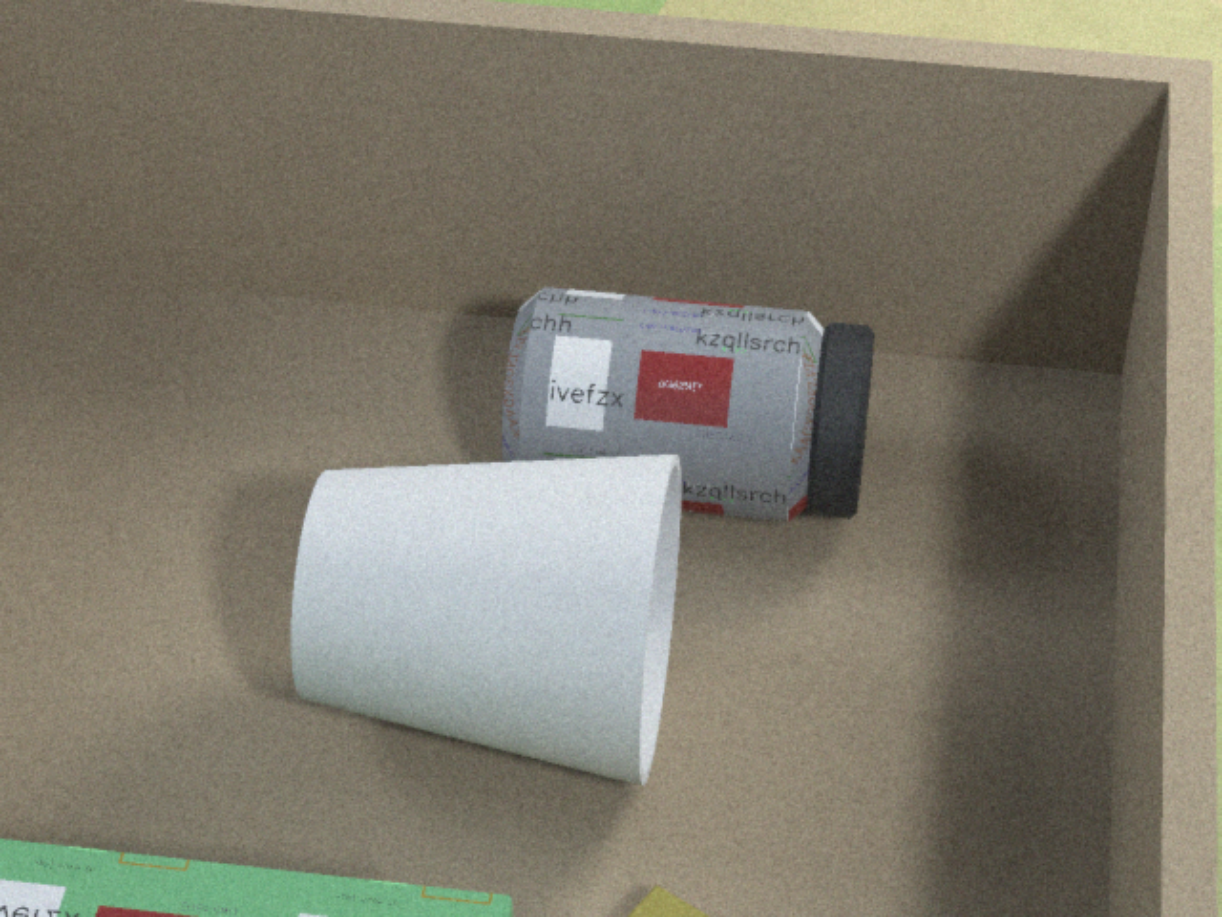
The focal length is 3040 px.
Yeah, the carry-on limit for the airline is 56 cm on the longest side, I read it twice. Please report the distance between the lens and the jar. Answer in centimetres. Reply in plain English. The depth is 88.3 cm.
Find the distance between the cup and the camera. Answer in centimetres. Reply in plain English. The depth is 79.9 cm.
